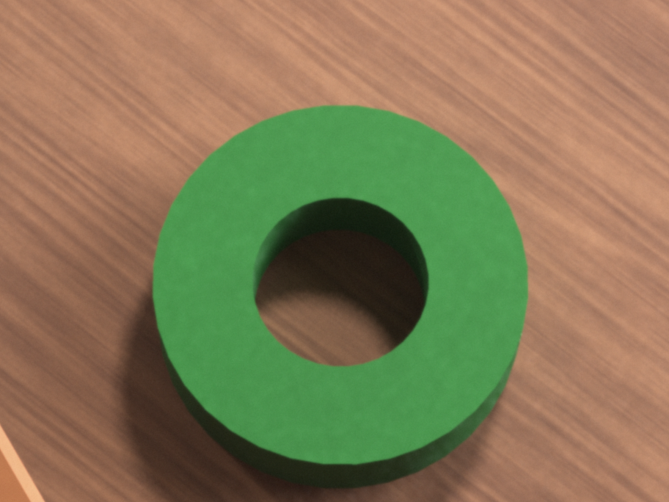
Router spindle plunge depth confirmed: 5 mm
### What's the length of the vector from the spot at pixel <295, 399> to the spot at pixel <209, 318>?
22 mm

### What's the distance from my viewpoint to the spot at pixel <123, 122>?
575 mm

